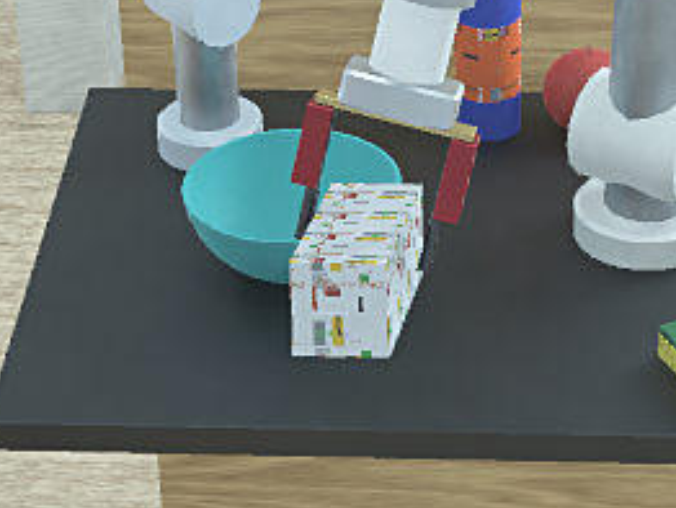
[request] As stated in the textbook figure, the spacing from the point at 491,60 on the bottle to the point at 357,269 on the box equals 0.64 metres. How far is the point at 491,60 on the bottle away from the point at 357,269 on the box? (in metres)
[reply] 0.64
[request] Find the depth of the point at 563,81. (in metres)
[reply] 2.63
